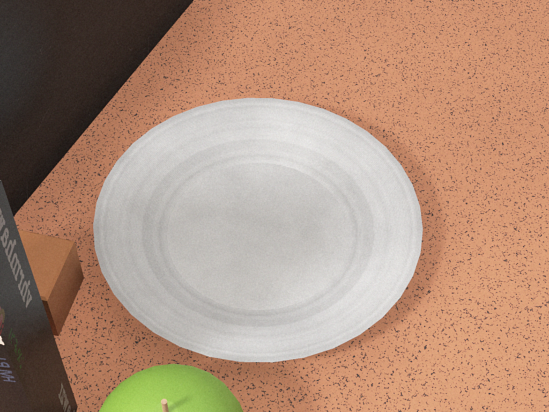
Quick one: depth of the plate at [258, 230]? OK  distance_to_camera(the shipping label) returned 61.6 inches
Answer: 20.9 inches.
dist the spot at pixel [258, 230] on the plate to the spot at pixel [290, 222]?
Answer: 0.8 inches.
